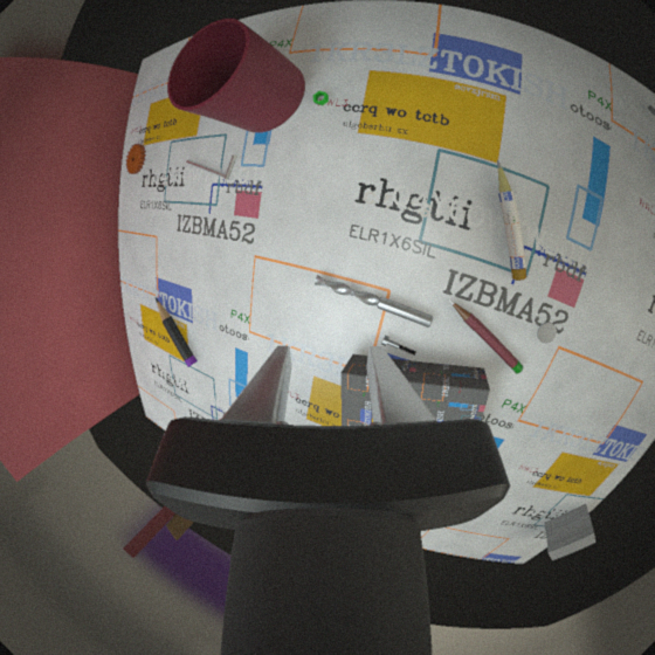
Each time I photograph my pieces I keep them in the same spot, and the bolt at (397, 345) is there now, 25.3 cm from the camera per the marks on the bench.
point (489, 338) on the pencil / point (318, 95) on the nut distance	26.6 cm
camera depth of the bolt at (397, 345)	25.3 cm
